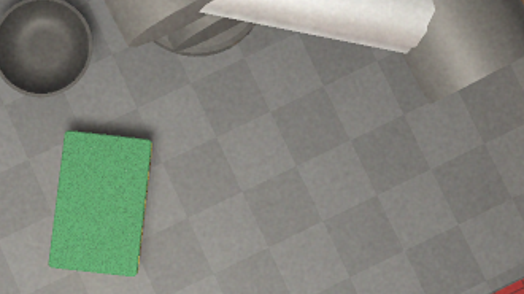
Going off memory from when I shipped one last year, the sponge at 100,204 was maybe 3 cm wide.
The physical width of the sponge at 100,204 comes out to 7 cm.
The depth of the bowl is 109 cm.
